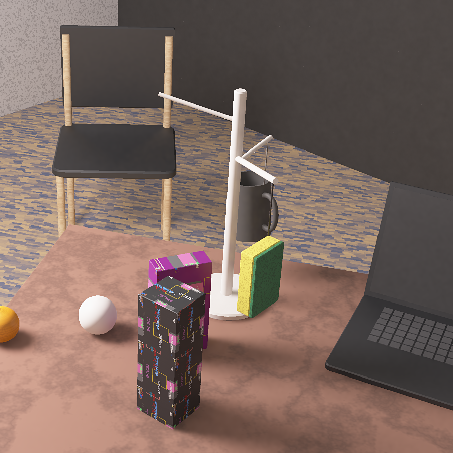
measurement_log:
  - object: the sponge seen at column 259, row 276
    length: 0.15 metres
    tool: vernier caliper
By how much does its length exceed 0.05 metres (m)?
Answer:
0.1 metres
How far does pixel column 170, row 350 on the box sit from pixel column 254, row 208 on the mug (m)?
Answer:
0.52 metres
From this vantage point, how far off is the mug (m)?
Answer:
1.96 metres
